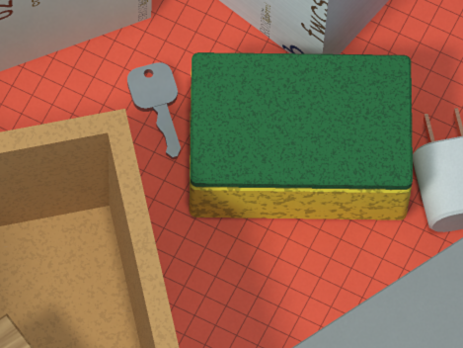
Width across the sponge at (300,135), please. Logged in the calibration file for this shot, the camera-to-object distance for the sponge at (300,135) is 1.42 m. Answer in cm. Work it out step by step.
Depth: about 142.0 cm (from the question)
Opposite edges: (190, 134), (412, 137)
Size in the image = sqrt((412 - 190)^2 + (137 - 134)^2) = 222 px
Focal length: about 3510 px
True size = depth * size in the image / focal length = 142.0 * 222 / 3510 = 9.0 cm
